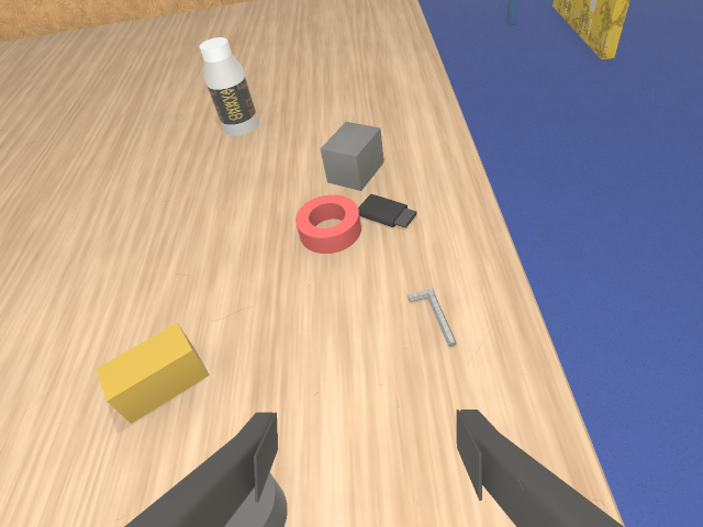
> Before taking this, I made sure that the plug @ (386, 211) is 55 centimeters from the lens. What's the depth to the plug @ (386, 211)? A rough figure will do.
55 centimeters, going by the figure you gave.
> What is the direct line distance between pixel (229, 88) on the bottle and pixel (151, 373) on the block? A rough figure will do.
43 centimeters
